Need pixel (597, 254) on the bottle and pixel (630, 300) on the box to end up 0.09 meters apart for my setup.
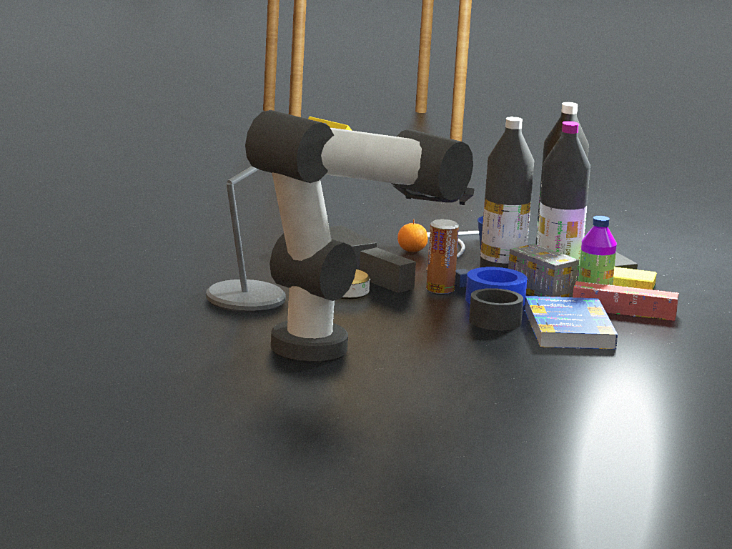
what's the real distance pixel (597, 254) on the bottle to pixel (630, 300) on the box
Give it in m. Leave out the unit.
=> 0.11
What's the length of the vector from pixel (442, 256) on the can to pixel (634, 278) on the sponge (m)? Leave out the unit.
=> 0.38
